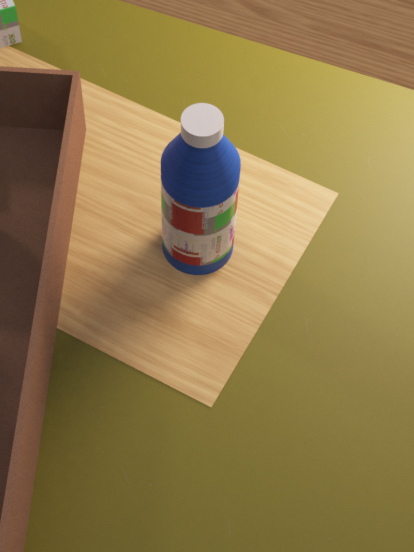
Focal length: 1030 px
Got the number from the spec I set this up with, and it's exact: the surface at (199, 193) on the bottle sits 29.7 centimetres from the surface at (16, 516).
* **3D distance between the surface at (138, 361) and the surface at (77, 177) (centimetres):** 20.9
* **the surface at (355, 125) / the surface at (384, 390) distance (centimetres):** 30.1
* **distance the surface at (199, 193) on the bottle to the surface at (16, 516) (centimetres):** 29.7
